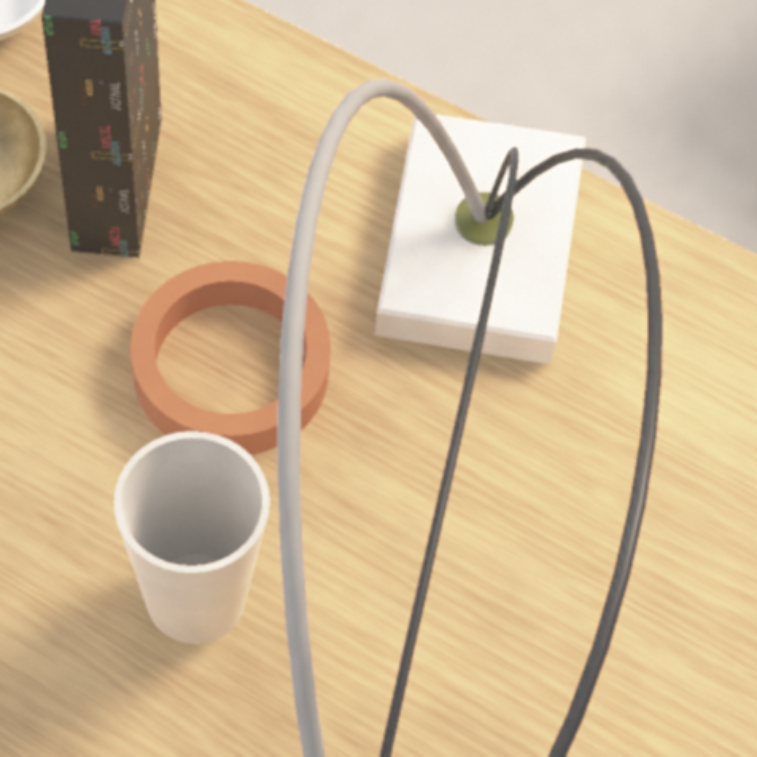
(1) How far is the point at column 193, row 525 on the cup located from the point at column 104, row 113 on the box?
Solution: approx. 7.8 inches
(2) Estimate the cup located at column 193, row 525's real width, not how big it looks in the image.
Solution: approx. 2.6 inches
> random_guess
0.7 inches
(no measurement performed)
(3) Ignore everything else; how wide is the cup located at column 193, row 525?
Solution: approx. 2.6 inches
